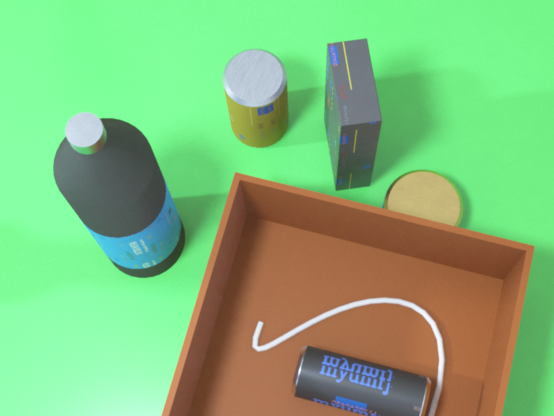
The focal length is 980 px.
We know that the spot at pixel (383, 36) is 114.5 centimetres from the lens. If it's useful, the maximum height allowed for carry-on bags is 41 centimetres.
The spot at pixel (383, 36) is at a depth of 114.5 centimetres.
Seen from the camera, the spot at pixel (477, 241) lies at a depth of 95 centimetres.
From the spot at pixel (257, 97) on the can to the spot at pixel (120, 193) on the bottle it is 21.9 centimetres.
